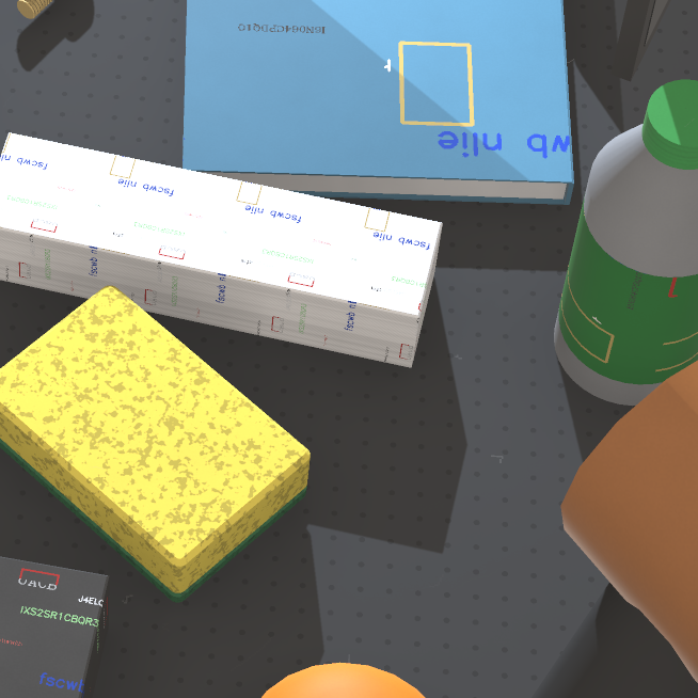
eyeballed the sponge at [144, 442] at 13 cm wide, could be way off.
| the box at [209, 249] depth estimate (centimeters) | 115 |
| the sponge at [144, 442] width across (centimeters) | 7.5 |
